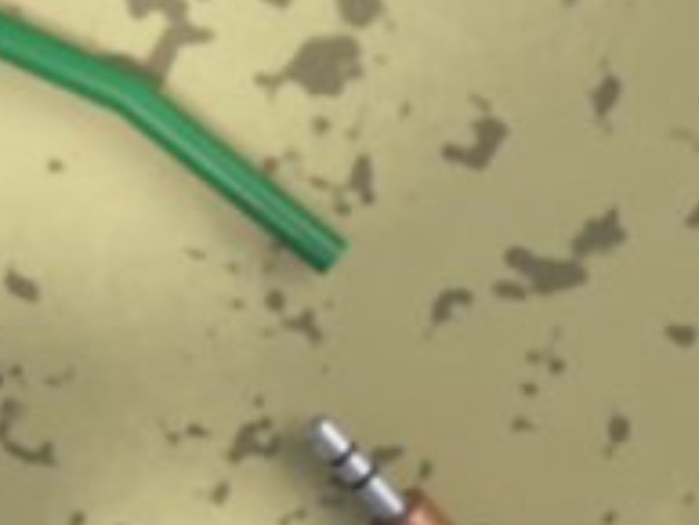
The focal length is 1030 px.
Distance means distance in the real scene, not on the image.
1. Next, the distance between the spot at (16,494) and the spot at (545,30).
around 3 inches
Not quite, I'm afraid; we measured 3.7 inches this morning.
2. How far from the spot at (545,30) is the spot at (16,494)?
3.7 inches
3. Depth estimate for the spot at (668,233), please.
around 5.2 inches
